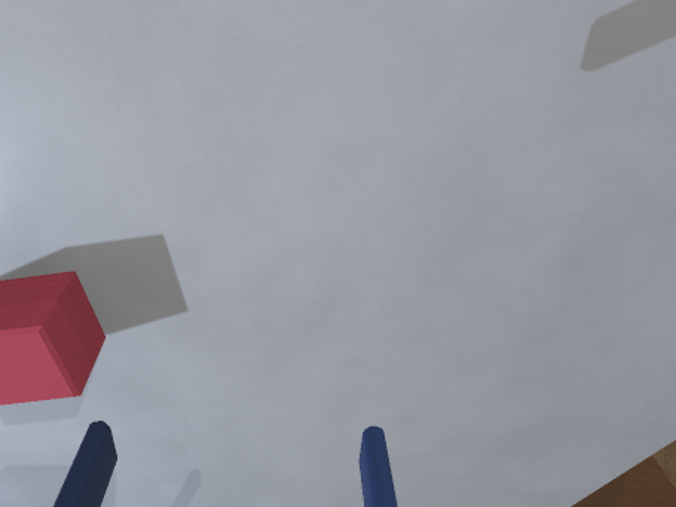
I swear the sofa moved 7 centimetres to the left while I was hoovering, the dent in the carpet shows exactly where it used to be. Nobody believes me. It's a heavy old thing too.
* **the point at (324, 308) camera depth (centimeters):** 21
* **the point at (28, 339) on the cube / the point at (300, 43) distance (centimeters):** 13
